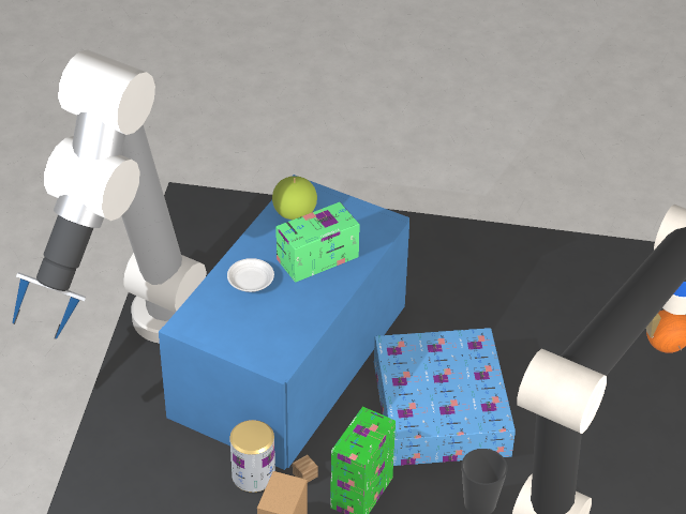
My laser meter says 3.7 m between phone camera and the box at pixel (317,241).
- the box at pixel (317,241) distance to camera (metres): 3.7
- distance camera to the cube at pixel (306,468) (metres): 3.69
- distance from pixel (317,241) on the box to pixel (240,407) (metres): 0.41
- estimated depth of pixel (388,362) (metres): 3.85
